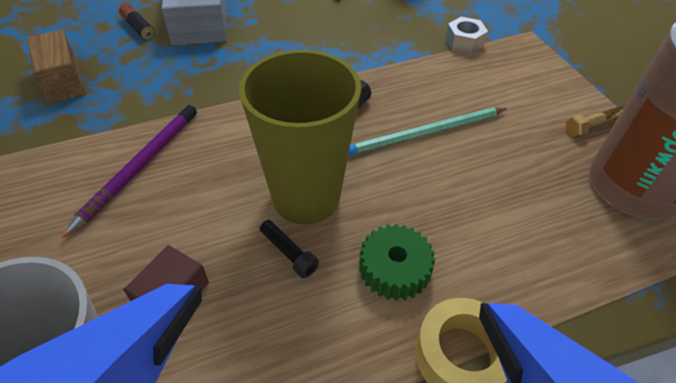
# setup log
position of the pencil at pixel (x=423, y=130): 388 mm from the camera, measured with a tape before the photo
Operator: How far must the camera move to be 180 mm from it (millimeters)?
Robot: 208 mm.
